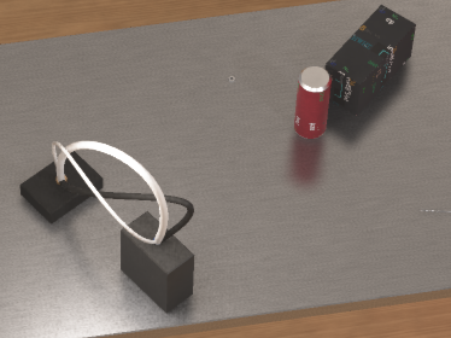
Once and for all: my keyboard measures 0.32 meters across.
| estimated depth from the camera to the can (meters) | 3.64 |
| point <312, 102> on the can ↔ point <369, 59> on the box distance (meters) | 0.14 |
